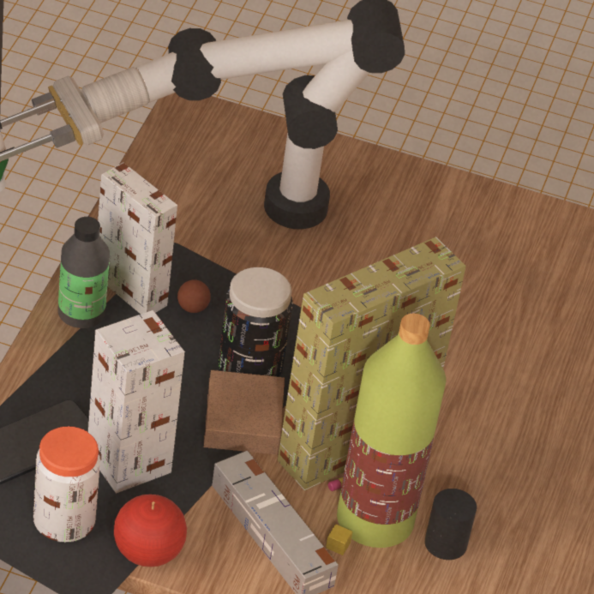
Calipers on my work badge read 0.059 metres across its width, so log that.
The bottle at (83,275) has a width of 0.06 metres.
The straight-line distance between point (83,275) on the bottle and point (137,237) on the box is 0.08 metres.
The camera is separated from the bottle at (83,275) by 2.94 metres.
